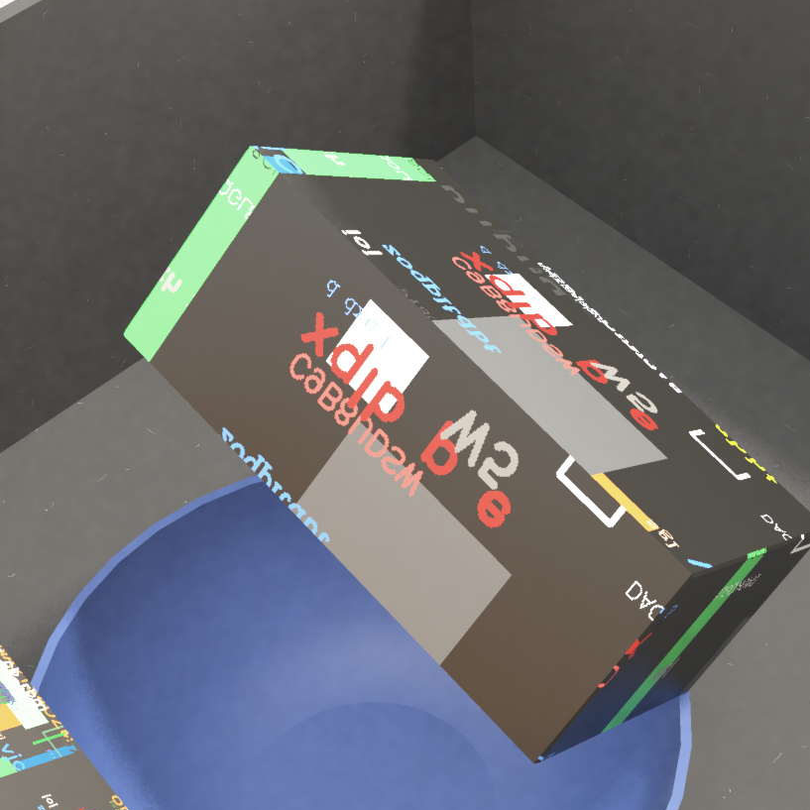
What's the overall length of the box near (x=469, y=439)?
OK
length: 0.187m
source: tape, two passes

0.187m

